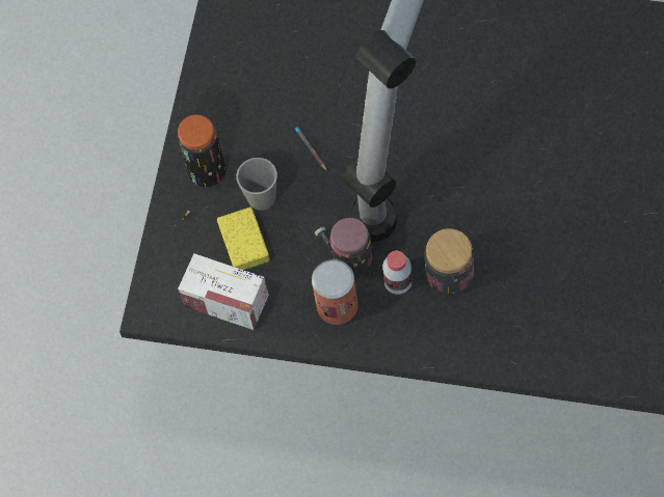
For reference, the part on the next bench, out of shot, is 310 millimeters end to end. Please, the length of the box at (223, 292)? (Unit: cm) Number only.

13

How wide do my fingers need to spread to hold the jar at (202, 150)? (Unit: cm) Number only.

6

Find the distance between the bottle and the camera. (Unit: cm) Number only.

300

